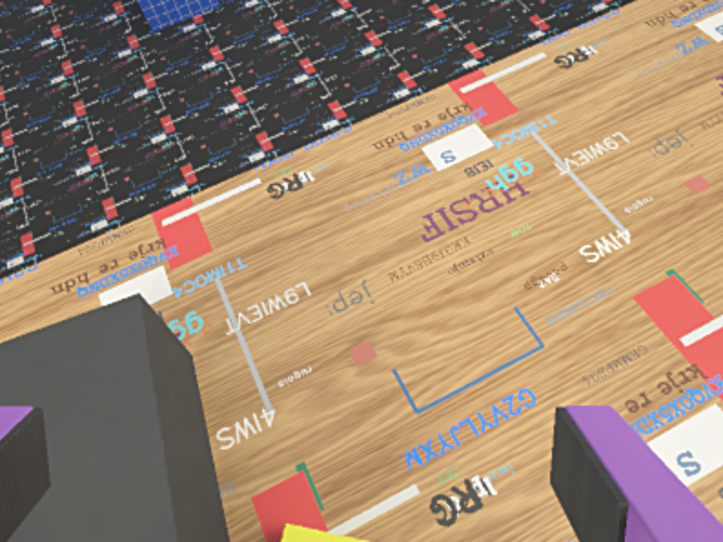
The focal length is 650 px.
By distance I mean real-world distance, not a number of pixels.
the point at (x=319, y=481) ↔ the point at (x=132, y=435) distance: 0.13 m.
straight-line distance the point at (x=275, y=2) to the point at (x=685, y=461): 2.13 m.
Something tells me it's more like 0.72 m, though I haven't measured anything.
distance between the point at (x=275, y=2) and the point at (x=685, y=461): 2.13 m.
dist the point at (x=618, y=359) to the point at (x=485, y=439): 0.11 m.
